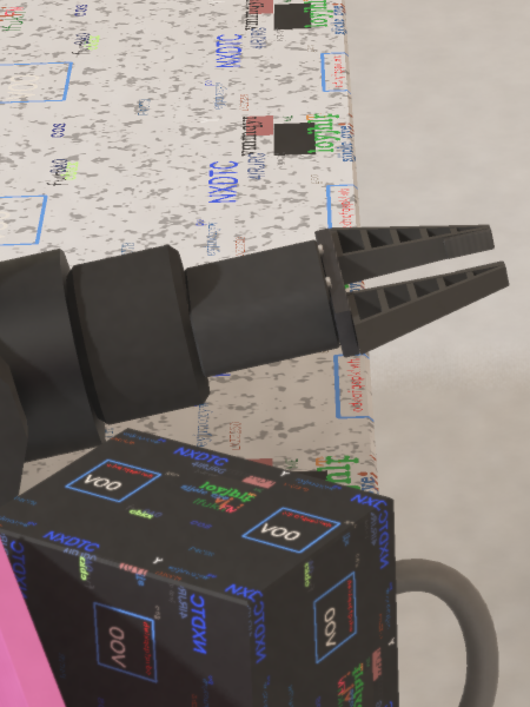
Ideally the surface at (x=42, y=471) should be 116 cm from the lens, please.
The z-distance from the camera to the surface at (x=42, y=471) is 120.8 cm.
